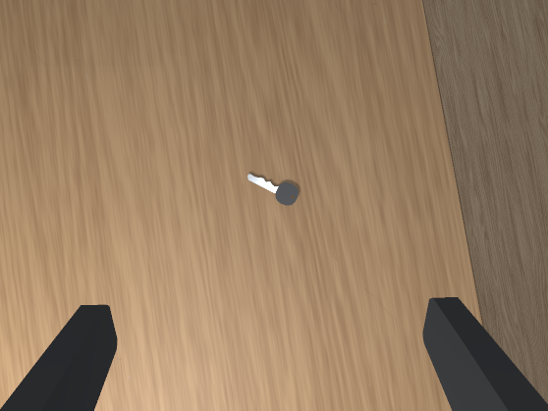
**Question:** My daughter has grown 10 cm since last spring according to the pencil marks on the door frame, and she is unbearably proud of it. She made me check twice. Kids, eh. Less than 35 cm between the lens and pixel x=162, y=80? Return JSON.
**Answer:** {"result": false}

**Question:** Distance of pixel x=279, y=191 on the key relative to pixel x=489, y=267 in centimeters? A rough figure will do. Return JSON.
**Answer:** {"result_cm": 113}

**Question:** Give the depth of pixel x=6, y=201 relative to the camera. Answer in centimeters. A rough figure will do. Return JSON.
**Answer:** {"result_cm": 42}

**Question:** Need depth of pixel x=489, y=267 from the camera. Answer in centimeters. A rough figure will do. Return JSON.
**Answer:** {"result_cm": 128}

